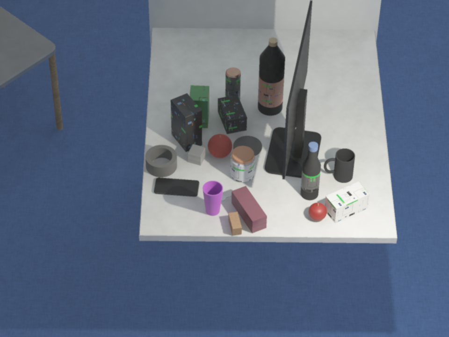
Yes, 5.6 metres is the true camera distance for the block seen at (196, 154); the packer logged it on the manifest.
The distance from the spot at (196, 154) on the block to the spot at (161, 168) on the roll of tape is 0.16 metres.
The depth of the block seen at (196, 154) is 5.6 metres.
